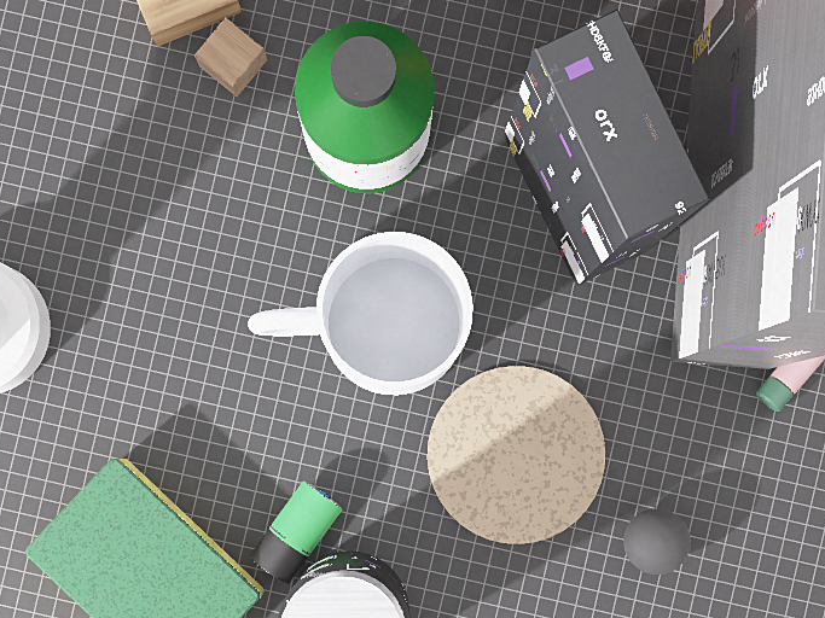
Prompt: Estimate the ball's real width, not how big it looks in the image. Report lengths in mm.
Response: 34 mm

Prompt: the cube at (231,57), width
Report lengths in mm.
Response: 30 mm

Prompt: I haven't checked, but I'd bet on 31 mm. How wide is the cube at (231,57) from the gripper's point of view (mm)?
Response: 30 mm

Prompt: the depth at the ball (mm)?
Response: 834 mm

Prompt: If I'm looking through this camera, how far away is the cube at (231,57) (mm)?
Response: 847 mm

